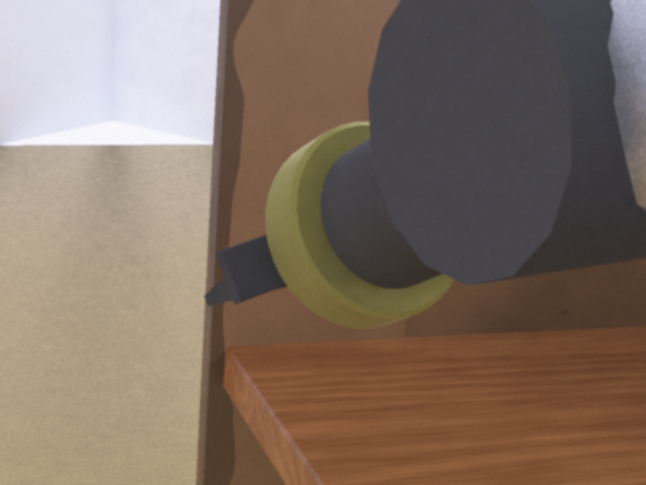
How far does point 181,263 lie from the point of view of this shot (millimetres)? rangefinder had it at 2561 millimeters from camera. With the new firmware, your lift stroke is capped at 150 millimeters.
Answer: 2561
